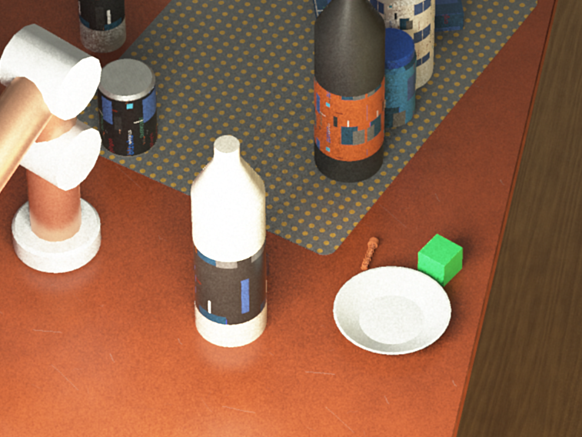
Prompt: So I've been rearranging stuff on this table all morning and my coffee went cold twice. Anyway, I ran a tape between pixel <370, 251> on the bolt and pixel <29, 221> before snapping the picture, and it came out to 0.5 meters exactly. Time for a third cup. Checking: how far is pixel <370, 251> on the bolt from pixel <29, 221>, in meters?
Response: 0.5

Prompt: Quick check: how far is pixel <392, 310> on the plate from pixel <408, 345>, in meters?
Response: 0.08

